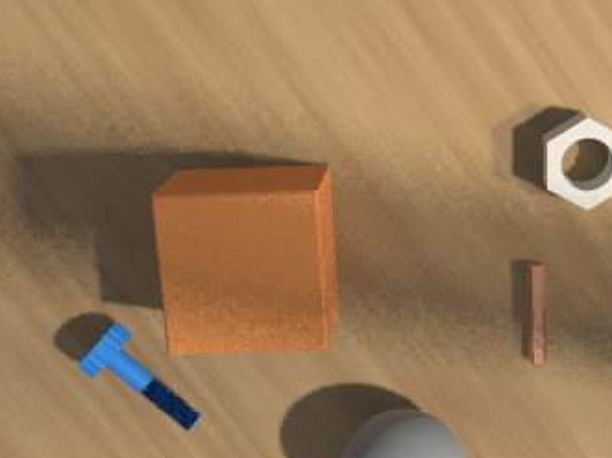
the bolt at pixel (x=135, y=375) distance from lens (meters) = 0.376
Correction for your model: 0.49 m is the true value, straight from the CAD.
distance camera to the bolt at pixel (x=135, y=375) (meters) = 0.49
